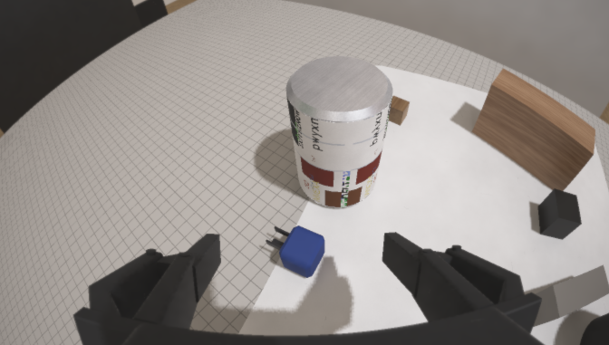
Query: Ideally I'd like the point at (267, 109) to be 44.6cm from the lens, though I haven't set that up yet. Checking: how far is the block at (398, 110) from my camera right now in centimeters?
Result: Maybe 29.5cm.
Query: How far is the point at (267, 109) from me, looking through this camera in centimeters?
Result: It's roughly 34.1cm from the lens.
